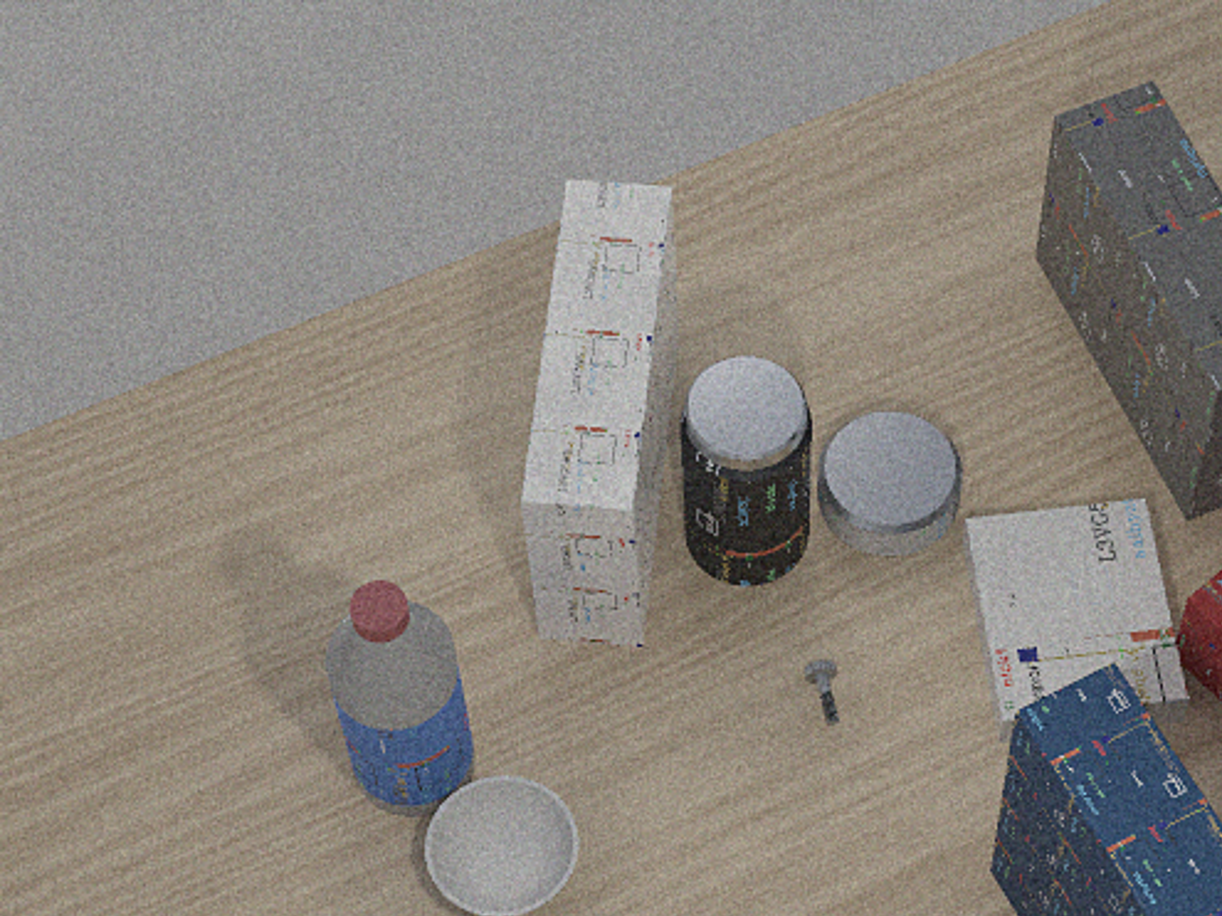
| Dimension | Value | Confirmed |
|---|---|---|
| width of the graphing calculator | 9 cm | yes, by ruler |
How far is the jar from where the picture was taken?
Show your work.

True span: about 7.0 cm
Edges: (682, 470), (808, 470)
Span in the image = 808 - 682 = 126 px
Focal length: about 3150 px
Distance = focal length * true span / span in the image = 3150 * 7.0 / 126 = 175.0 cm
